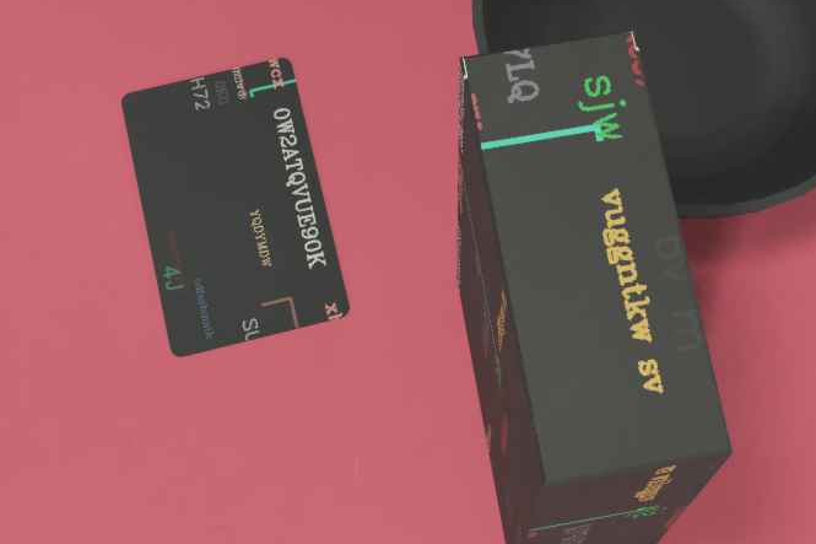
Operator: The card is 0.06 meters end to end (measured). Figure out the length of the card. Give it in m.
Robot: 0.06 meters
